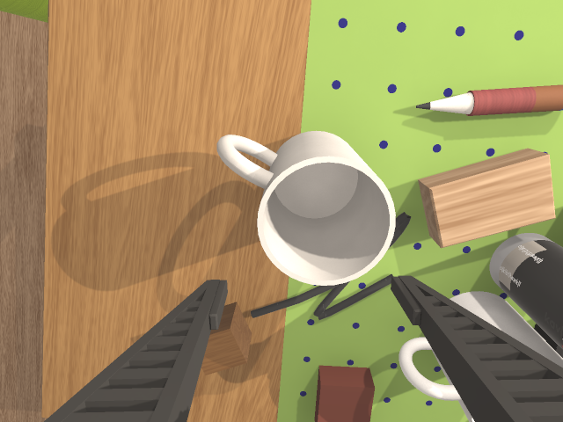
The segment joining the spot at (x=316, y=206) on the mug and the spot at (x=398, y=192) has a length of 65 mm.
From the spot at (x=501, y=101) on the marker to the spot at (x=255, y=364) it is 295 mm.
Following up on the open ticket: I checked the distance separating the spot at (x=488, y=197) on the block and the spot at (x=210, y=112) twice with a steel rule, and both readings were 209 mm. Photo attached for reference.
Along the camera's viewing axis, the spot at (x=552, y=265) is 257 mm out.
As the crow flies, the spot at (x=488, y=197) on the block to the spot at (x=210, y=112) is 209 mm.
